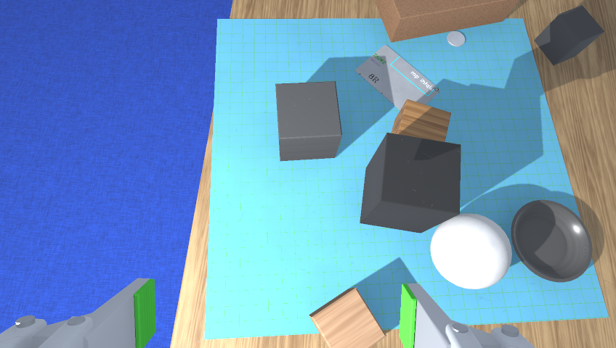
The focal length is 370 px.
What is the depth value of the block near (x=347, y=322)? Maybe 29.5 cm.
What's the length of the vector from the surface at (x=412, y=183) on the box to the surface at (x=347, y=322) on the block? That's roughly 12.3 cm.
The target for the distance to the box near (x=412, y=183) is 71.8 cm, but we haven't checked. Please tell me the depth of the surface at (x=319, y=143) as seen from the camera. Roughly 34.6 cm.
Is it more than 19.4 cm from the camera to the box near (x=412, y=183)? yes
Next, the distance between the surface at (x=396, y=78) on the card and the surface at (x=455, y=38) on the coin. Around 9.7 cm.
